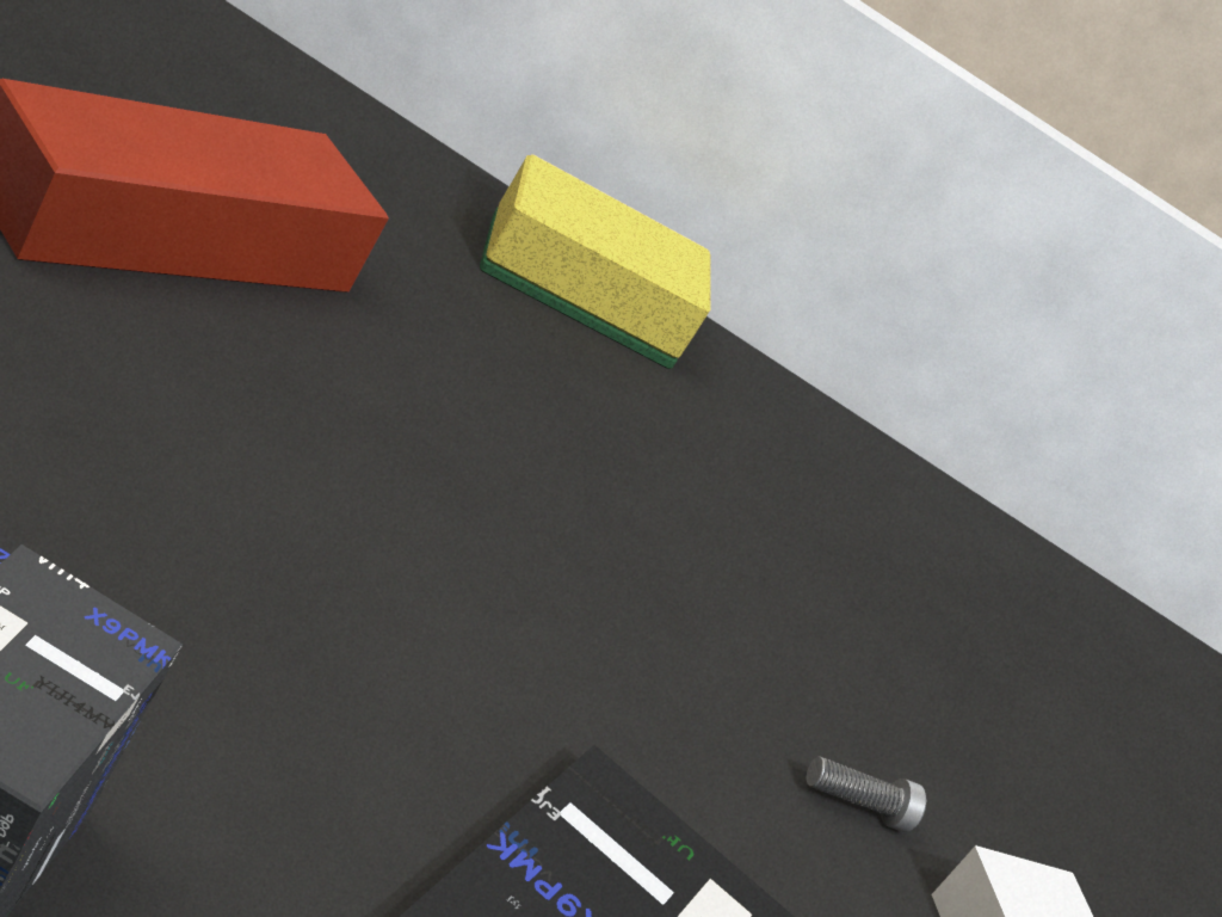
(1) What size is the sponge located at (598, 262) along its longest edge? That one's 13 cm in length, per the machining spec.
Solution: 13 cm
